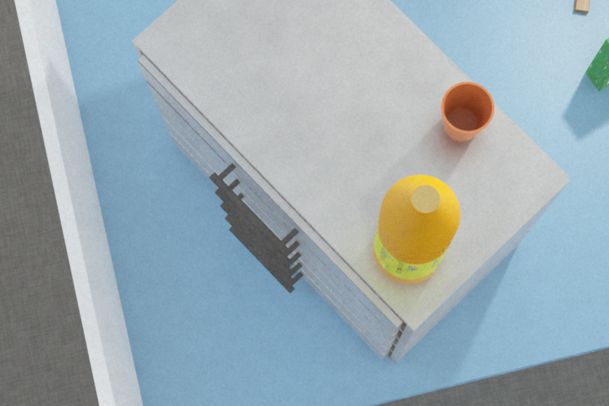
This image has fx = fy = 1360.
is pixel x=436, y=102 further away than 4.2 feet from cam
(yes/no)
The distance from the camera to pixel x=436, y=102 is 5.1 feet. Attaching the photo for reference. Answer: yes
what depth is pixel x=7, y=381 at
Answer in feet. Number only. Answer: 8.1
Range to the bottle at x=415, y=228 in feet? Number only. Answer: 4.2
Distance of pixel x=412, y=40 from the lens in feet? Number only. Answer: 5.2
